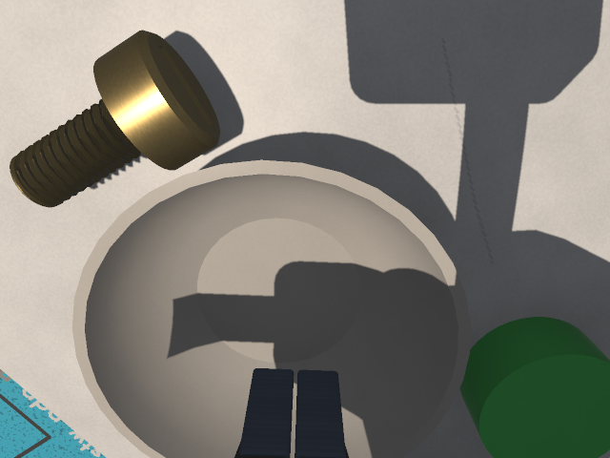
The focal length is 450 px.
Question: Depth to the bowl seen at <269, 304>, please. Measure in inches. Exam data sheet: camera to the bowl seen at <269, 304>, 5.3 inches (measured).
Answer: 5.3 inches

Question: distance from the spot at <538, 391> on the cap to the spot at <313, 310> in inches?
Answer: approx. 2.7 inches

